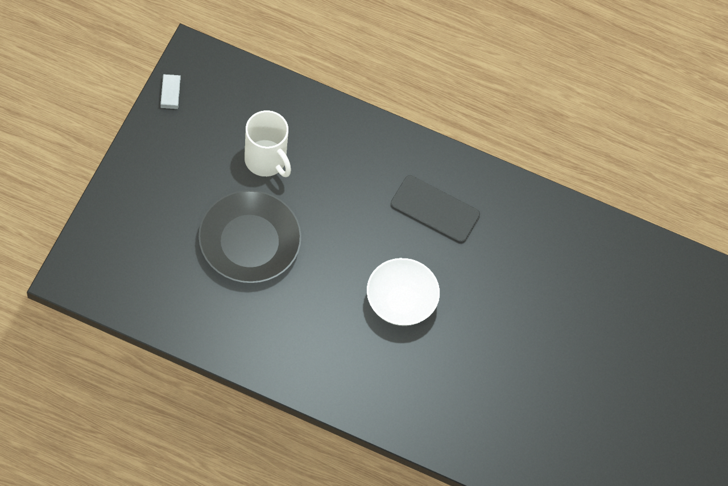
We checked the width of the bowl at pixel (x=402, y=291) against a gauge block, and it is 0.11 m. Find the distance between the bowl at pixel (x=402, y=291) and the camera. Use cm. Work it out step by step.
True span ≈ 11.0 cm (as stated)
Edges: (367, 291), (439, 291)
Apparent span = 439 − 367 = 72 px
Focal length ≈ 2070 px
Distance from the camera = focal length × true span / apparent span = 2070 × 11.0 / 72 = 316.2 cm
